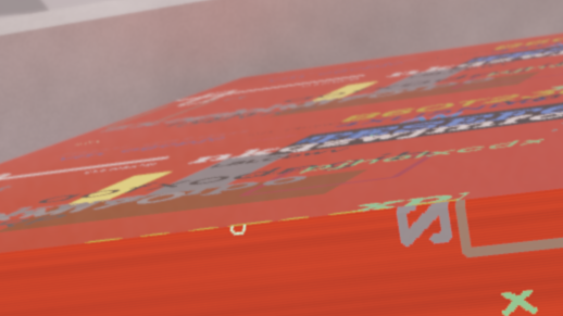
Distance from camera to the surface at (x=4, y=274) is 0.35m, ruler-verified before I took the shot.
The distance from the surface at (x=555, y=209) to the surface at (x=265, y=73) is 0.37m.
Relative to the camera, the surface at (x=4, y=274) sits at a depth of 0.35m.
